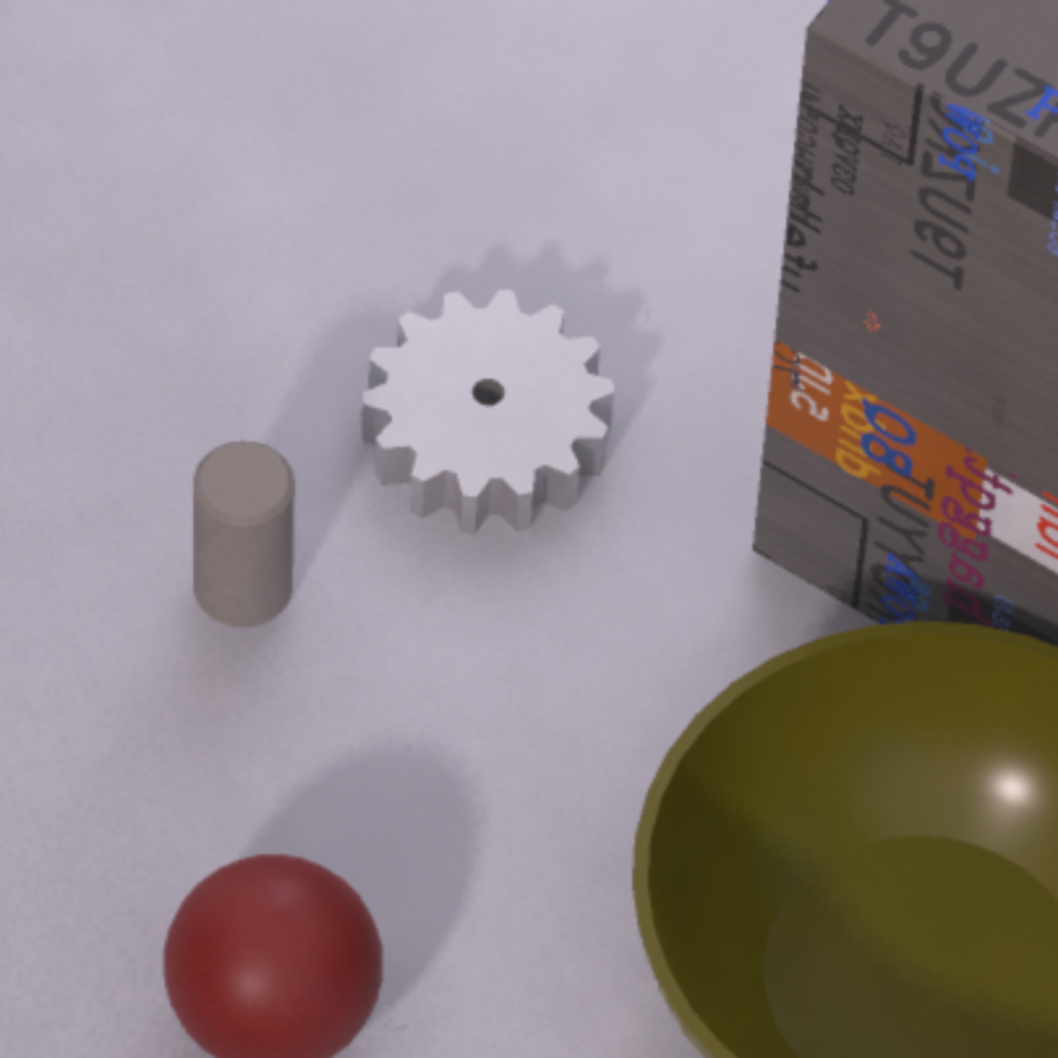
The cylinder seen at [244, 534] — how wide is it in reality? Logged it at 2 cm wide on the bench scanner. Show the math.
Physical size ≈ 2.0 cm (your figure)
No estimate is needed, so the answer is 2.0 cm.
